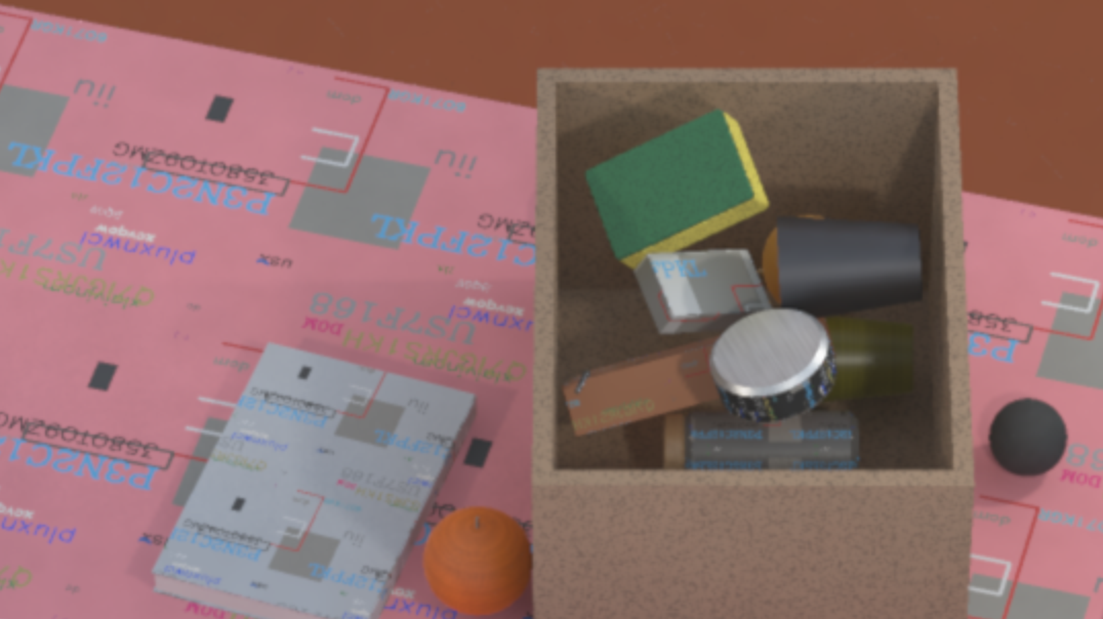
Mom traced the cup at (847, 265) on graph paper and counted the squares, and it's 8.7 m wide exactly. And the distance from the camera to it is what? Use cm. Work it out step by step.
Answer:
8.7 m can't be right, so I'll go by the picture.
Actual span ≈ 6.5 cm
Endpoints: (849, 220), (849, 312)
Span in pixels = 312 − 220 = 92 px
Focal length ≈ 7270 px
Depth = focal length × actual span / span in pixels = 7270 × 6.5 / 92 = 513.6 cm
